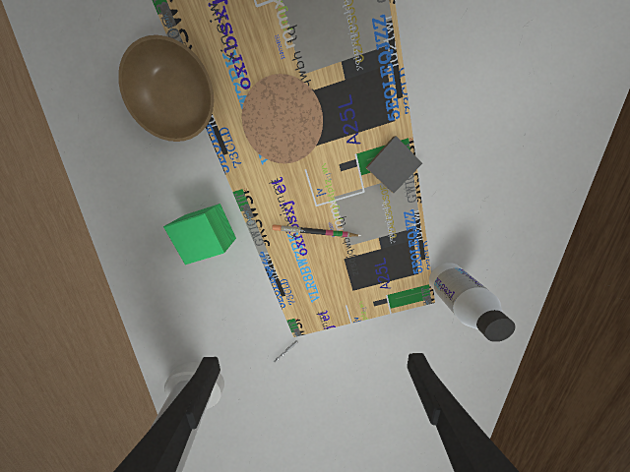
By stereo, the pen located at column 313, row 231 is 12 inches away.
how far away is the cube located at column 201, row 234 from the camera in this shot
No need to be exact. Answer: 10 inches.
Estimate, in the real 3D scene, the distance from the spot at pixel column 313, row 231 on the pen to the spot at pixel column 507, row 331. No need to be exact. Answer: 9 inches.
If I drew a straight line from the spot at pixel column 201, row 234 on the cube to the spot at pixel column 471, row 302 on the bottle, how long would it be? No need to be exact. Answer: 12 inches.
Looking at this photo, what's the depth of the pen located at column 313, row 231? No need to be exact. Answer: 12 inches.
